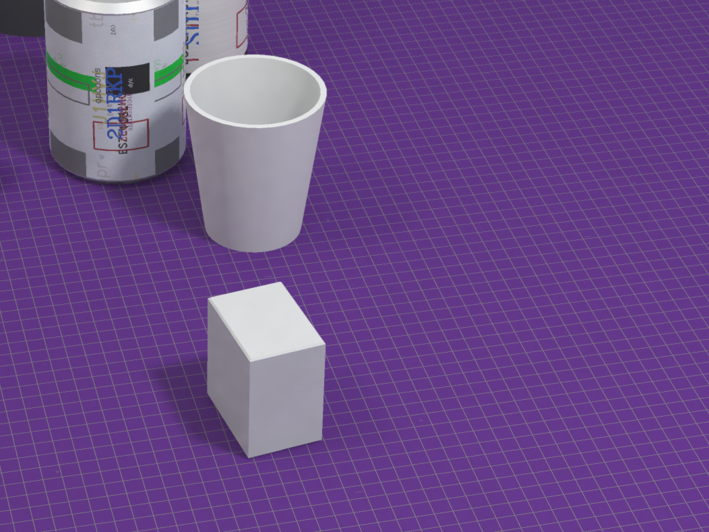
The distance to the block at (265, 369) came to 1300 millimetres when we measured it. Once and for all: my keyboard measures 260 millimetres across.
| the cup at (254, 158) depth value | 1447 millimetres |
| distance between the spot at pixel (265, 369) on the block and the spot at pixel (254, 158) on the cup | 191 millimetres |
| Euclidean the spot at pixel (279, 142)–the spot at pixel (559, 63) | 335 millimetres |
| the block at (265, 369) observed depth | 1300 millimetres |
